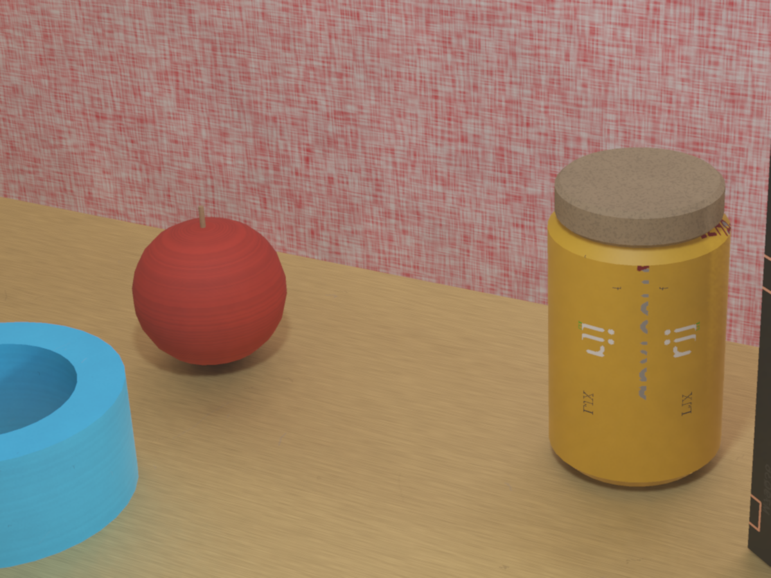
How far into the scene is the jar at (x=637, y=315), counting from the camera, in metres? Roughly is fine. 0.67
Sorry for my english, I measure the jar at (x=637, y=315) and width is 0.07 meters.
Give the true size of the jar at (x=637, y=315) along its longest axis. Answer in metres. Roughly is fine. 0.14
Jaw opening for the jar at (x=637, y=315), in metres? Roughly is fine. 0.07
